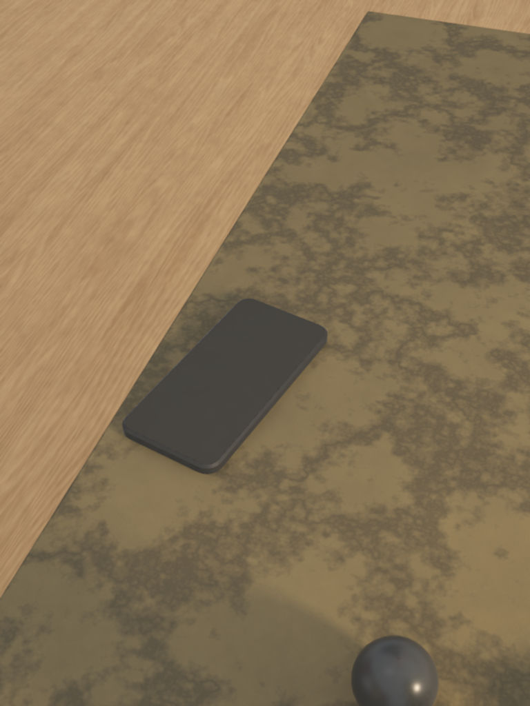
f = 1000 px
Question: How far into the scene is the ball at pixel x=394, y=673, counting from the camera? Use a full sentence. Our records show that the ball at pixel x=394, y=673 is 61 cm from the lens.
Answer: The camera sees the ball at pixel x=394, y=673 at a depth of 61 cm.

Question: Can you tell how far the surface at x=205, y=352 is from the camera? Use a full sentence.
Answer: The surface at x=205, y=352 sits 88 cm from the camera.

